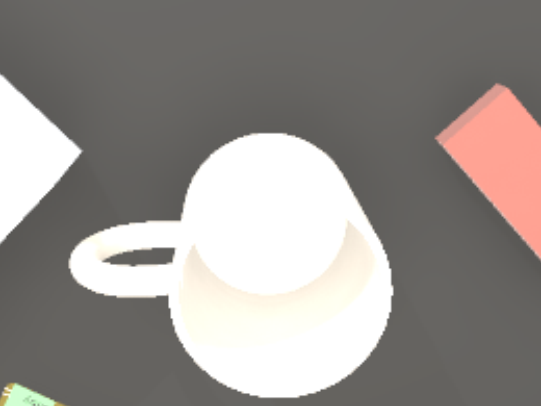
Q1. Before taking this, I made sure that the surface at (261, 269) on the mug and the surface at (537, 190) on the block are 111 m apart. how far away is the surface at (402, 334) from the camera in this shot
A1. 415 mm.

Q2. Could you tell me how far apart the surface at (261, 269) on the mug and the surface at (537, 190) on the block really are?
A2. It looks closer to 111 mm, so I'd double-check that 111 m.

